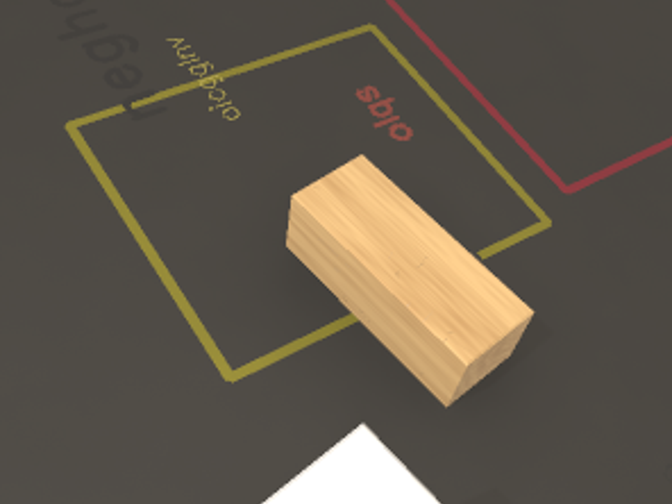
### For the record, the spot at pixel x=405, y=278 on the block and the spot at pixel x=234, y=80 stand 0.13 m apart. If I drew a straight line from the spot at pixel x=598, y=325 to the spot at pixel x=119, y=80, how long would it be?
0.205 m

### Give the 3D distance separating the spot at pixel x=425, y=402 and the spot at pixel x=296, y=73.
0.155 m

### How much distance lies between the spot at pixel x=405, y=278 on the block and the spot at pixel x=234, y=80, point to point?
0.13 m

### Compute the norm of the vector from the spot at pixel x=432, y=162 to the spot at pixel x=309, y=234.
0.076 m

